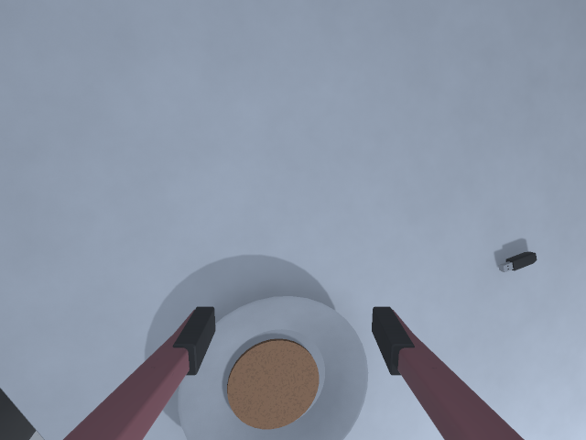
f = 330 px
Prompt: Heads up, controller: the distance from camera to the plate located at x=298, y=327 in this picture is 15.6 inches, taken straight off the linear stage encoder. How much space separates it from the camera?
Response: 15.6 inches.

